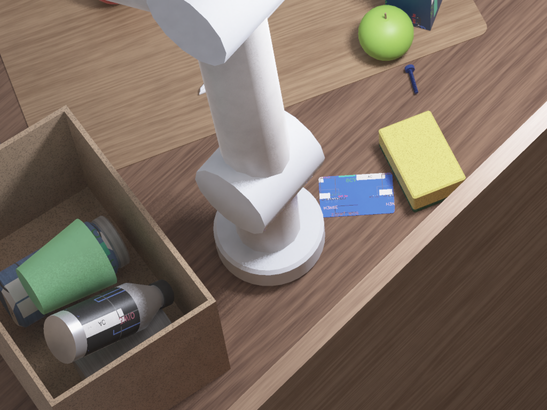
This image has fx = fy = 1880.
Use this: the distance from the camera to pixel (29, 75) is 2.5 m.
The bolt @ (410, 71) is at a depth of 2.45 m.
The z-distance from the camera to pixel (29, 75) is 2.5 m.
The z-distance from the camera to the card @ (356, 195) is 2.38 m.
